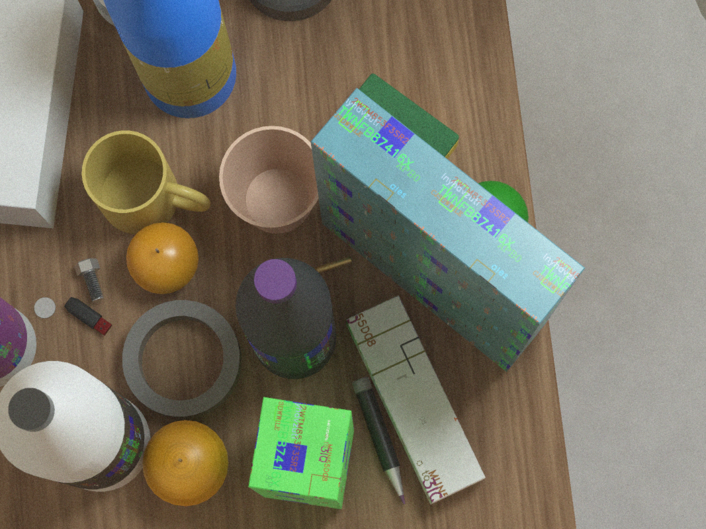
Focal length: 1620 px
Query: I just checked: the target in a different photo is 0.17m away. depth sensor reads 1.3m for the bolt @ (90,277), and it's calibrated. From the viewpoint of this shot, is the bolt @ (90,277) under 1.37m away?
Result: yes
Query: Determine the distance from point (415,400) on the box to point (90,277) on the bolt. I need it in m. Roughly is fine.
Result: 0.28
